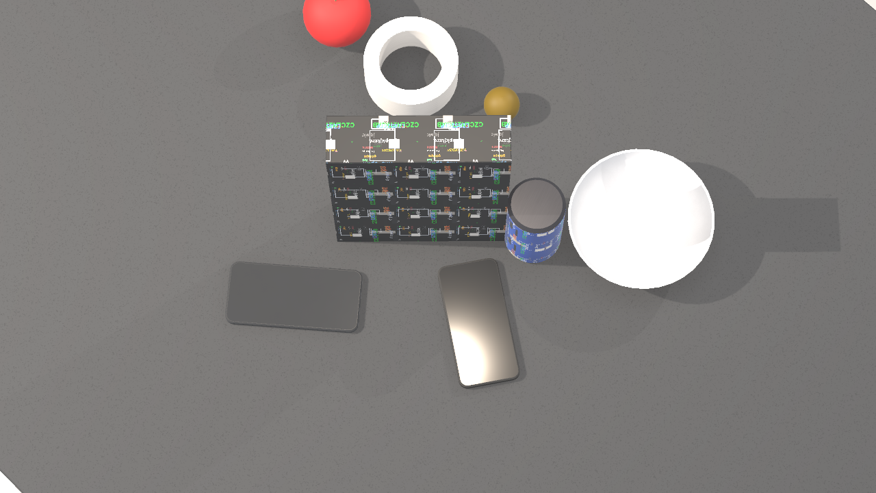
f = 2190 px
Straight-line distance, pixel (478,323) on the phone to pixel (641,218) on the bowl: 0.23 m.
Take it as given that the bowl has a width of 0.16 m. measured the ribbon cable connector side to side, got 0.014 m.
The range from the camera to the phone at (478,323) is 2.4 m.
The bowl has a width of 0.16 m.
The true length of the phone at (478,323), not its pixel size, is 0.14 m.
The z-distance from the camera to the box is 2.23 m.
